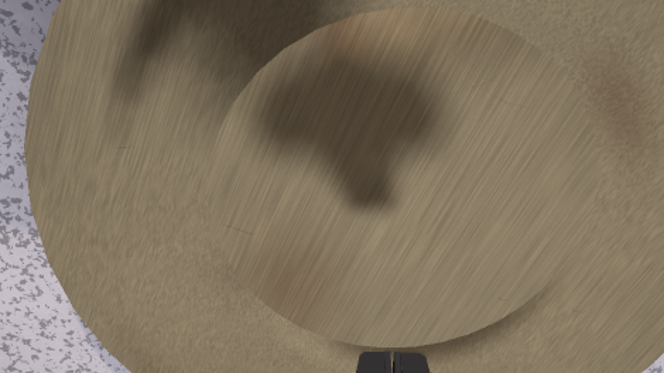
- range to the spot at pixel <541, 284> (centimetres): 17.8
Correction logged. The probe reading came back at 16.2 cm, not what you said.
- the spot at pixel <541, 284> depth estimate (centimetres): 16.2
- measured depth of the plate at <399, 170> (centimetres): 14.5
